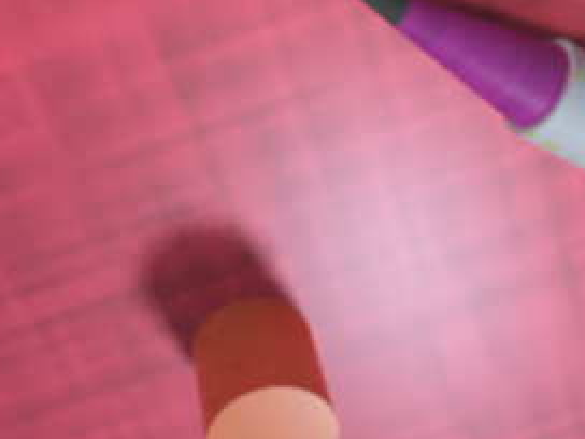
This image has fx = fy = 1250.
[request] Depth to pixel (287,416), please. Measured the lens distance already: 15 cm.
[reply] 15 cm
